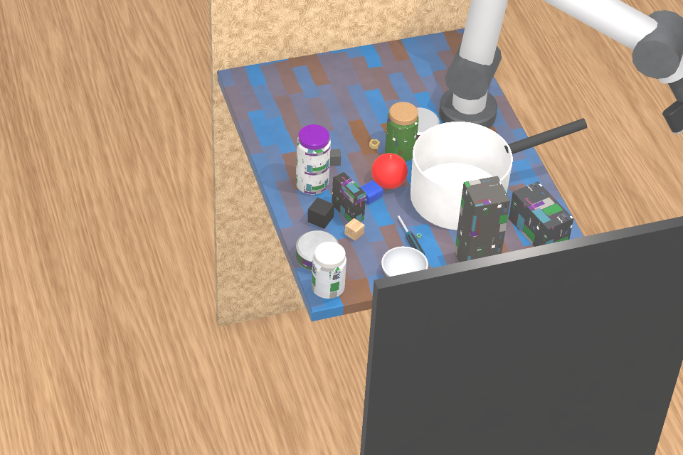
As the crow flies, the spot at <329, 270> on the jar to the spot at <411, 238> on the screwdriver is 0.24 m.
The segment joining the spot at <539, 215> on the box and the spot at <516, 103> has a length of 1.68 m.
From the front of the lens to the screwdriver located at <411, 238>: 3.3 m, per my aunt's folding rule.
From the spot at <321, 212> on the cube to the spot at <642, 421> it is 0.75 m.
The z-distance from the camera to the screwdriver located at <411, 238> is 3.3 m.
